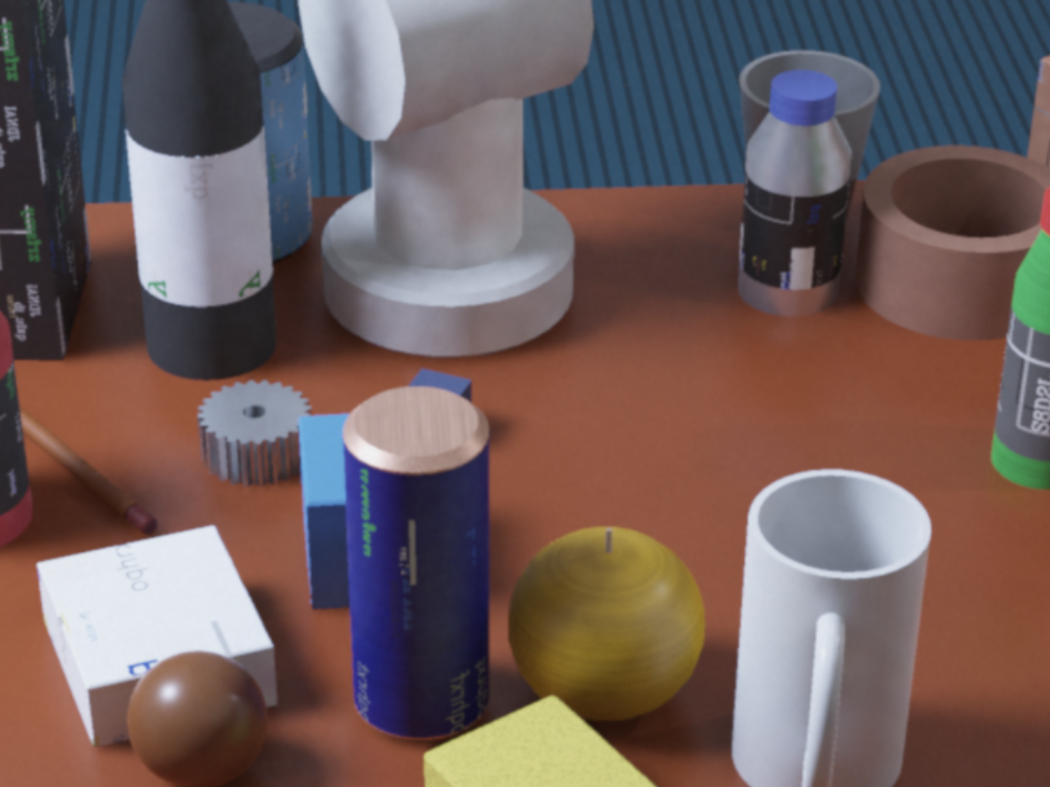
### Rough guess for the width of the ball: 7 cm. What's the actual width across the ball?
It's about 5.1 cm across.

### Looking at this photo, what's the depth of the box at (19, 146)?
I'd say 118 cm.

